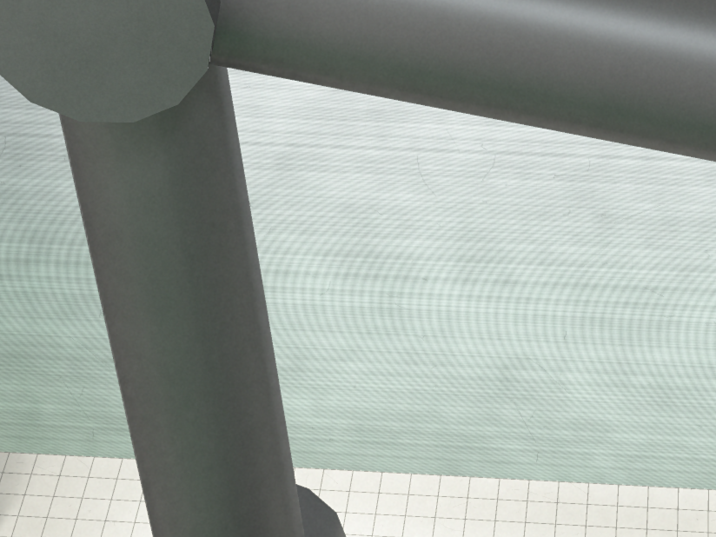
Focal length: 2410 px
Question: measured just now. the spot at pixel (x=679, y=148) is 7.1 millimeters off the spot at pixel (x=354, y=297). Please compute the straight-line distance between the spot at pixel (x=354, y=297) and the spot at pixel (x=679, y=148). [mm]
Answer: I think there's been a mix-up: it looks like 782 millimeters, not 7.1 millimeters.

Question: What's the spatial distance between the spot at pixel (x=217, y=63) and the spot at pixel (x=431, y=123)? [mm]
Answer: 658 millimeters.

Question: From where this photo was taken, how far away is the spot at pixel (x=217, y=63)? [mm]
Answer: 1076 millimeters.

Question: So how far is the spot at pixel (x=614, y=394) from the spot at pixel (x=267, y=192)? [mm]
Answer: 320 millimeters.

